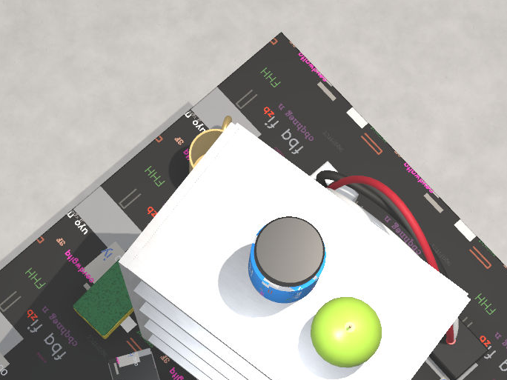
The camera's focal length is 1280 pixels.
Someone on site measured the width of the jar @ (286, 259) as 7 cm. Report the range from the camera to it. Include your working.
Real span = 7.0 cm, as given
Edge pixels: (252, 243), (319, 275)
Span in pixels = √((319 - 252)² + (275 - 243)²) = 74 px
Depth = focal length × real span / span in pixels = 1280 × 7.0 / 74 = 121.1 cm
